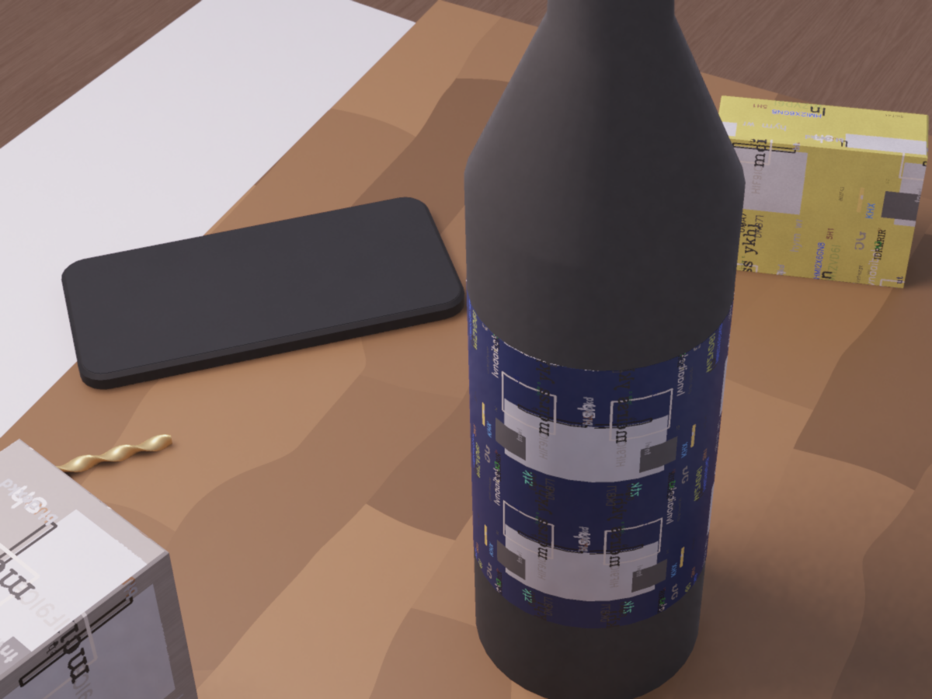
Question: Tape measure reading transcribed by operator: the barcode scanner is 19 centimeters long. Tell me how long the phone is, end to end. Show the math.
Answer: Distance ≈ 73.4 cm
Endpoints: (71, 328), (447, 253)
Size in the image = √((447 − 71)² + (328 − 253)²) = 383 px
Focal length ≈ 1830 px
True size = distance × size in the image / focal length = 73.4 × 383 / 1830 = 15.4 cm
